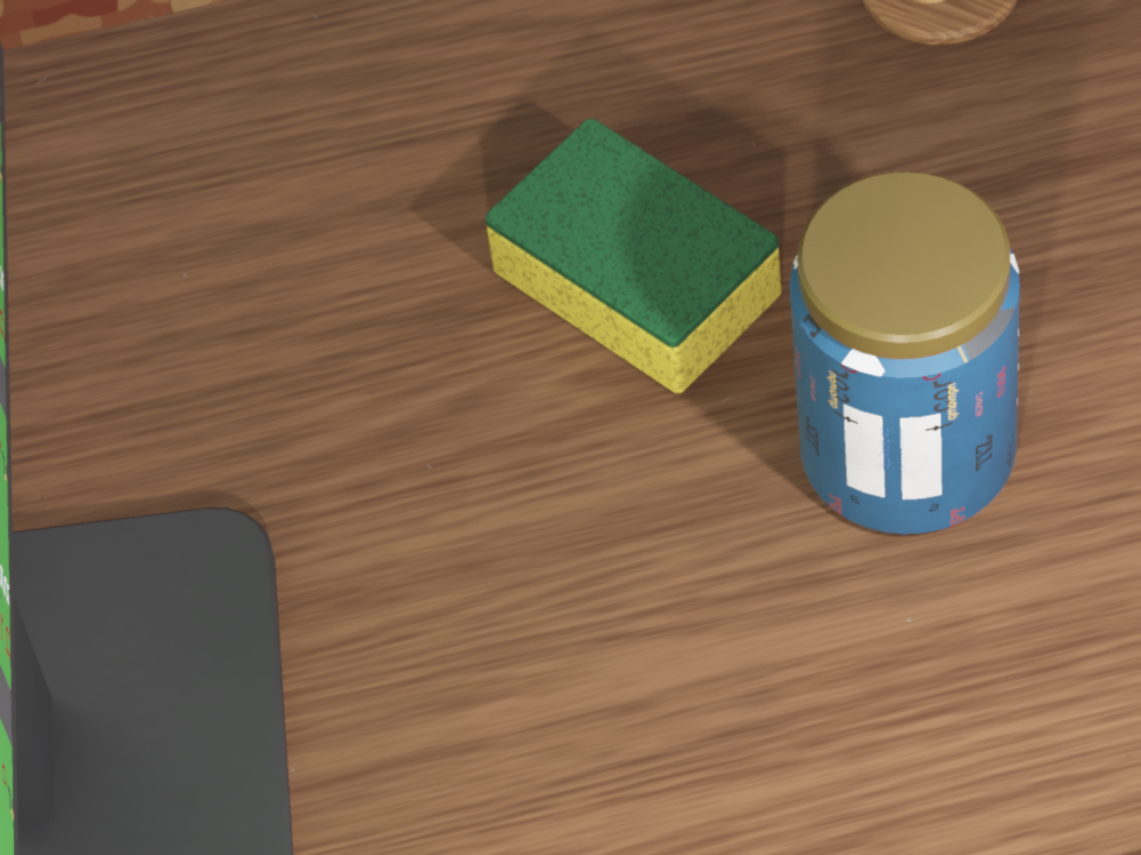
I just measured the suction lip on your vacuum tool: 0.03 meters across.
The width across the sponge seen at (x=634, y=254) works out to 0.08 meters.
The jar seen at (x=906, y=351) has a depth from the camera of 1.5 meters.
